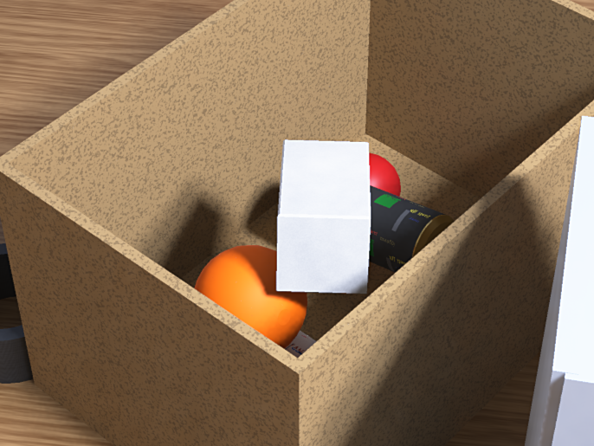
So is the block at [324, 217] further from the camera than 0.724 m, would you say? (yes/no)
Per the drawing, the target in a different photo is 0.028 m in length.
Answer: yes
